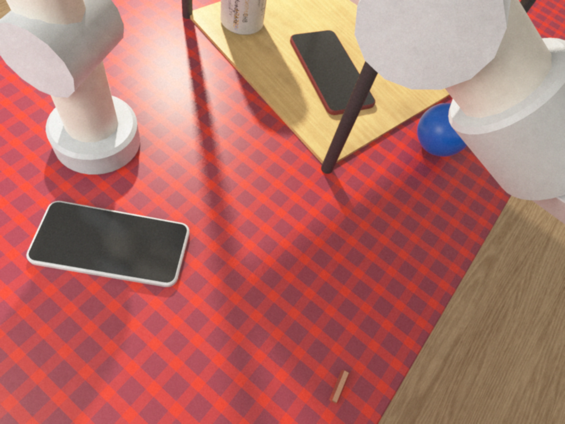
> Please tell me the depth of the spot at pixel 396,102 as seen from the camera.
59.3 cm or so.
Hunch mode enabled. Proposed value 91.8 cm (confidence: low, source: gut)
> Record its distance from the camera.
59.3 cm, roughly.
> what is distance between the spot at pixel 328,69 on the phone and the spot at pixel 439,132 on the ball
It comes to 17.7 cm.
